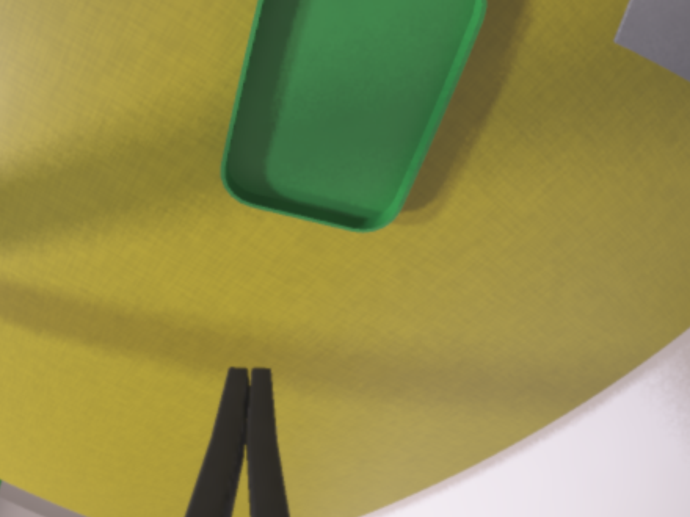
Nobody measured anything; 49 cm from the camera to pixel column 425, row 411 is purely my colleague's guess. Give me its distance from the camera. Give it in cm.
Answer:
38
